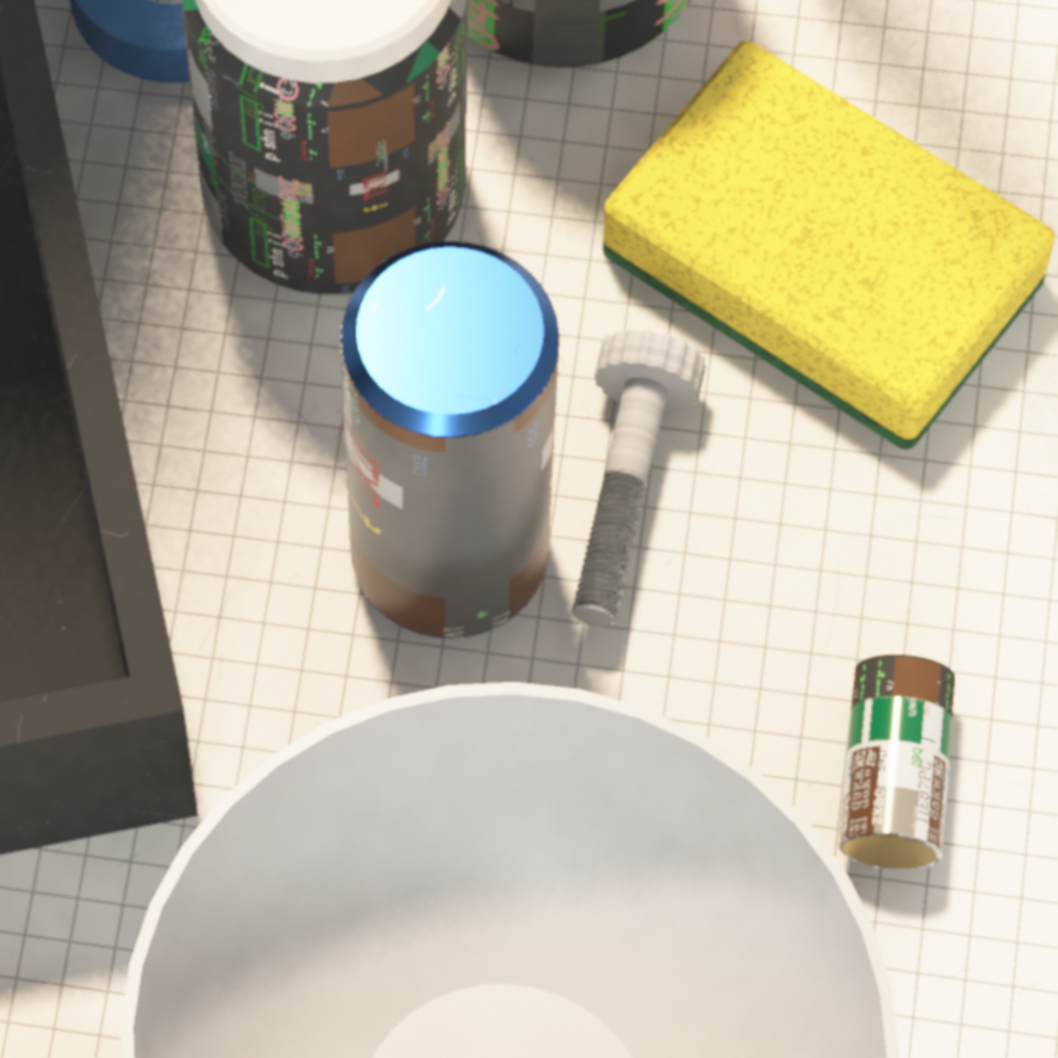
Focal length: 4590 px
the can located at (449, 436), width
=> 51 millimetres
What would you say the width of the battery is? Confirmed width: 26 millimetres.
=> 26 millimetres
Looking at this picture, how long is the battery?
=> 57 millimetres
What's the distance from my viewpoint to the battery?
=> 1199 millimetres
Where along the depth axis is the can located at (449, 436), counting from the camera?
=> 1133 millimetres
